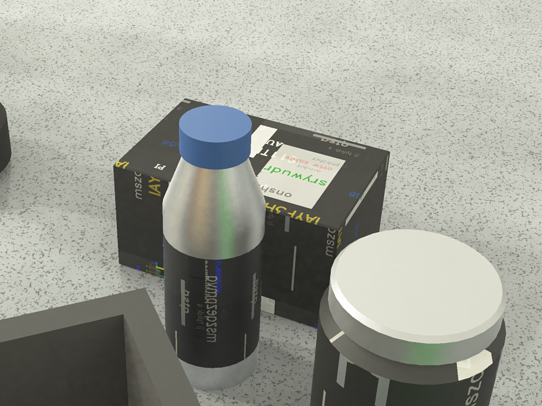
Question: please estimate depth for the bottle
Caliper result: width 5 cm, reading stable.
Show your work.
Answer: Physical size = 5.0 cm (given)
Edges: (163, 247), (263, 247)
Size in pixels = 263 - 163 = 100 px
Focal length ≈ 990 px
Distance from the camera = focal length * physical size / size in pixels = 990 * 5.0 / 100 = 49.5 cm
